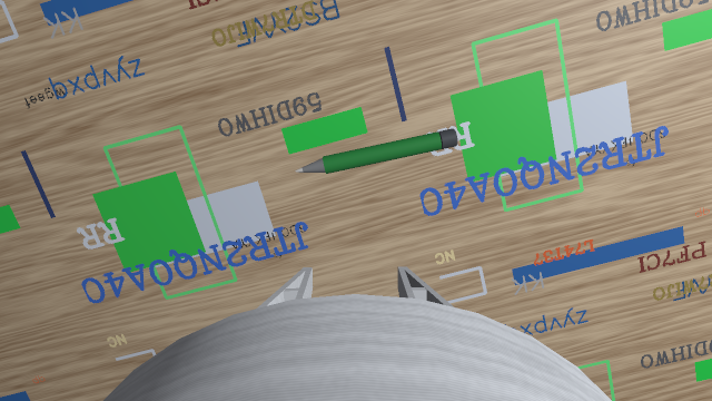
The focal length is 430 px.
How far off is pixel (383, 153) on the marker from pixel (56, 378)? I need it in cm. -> About 37 cm.
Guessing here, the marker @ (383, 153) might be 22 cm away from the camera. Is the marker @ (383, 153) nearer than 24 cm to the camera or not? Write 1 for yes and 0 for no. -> 0
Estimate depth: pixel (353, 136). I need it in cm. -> About 35 cm.
